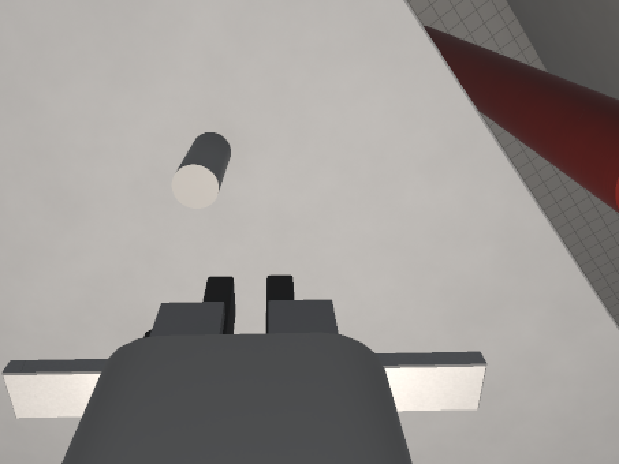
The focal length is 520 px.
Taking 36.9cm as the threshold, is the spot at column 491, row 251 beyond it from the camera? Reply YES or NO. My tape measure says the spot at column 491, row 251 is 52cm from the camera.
YES.

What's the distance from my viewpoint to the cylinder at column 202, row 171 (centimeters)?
Around 38.1cm.

